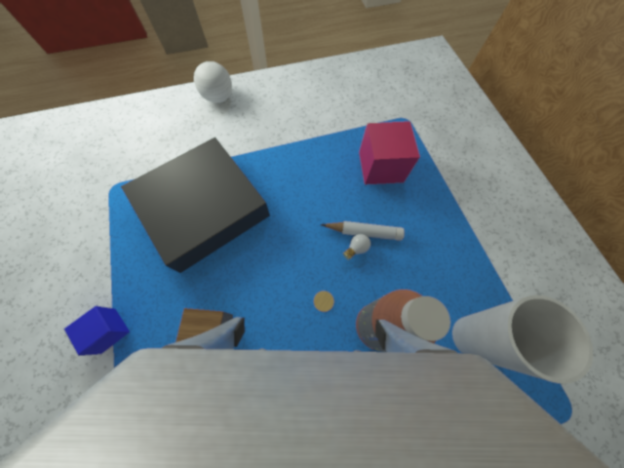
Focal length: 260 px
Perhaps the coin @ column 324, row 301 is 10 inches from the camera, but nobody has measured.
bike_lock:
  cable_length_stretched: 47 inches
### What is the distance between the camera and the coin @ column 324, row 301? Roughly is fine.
13 inches.

